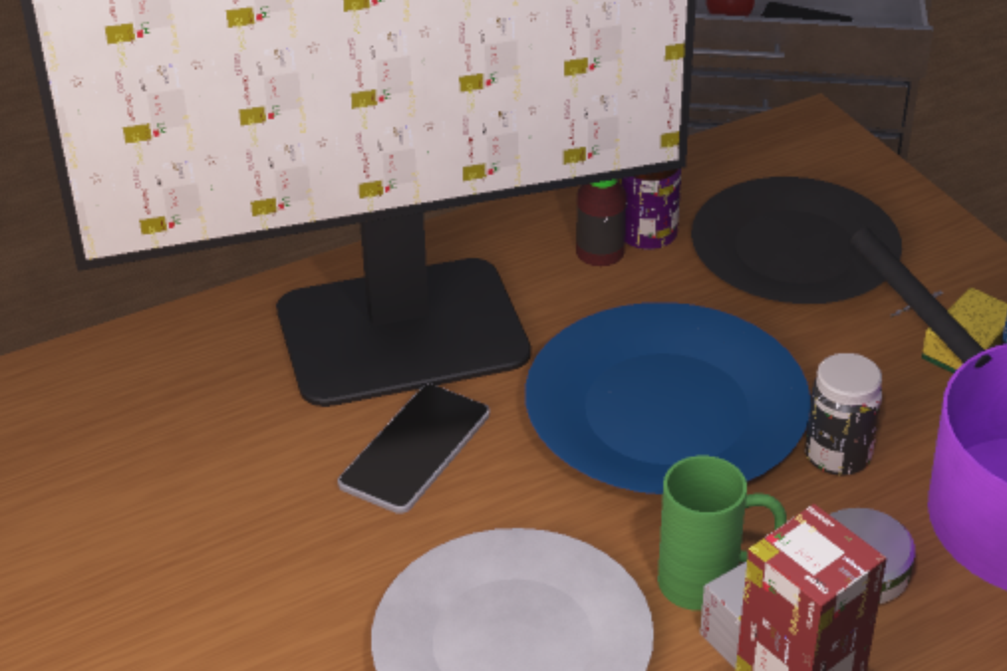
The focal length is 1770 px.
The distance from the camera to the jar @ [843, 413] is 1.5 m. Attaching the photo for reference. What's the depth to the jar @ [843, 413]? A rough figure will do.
1.5 m from the camera.
